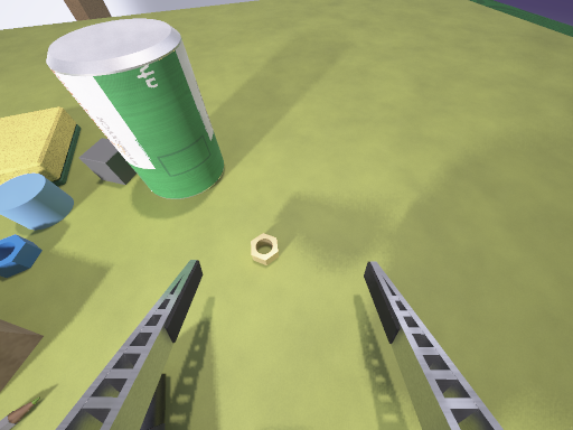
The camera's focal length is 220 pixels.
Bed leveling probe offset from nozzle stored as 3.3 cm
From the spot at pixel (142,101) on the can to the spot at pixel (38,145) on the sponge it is 17 cm.
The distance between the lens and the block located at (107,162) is 19 cm.
